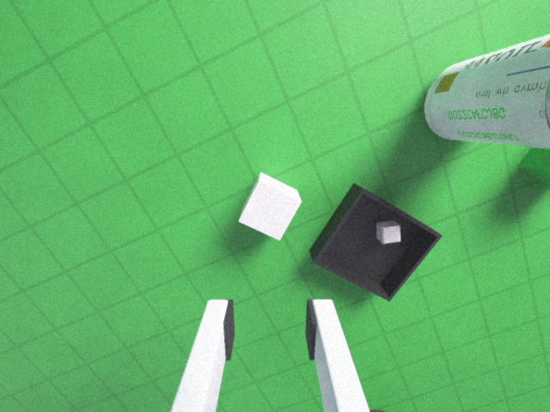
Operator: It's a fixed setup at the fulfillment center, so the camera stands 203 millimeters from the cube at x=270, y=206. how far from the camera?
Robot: 203 millimeters
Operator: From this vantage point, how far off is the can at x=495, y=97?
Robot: 146 millimeters
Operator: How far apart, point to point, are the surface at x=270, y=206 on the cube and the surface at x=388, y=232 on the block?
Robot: 107 millimeters
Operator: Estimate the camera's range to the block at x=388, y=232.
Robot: 230 millimeters
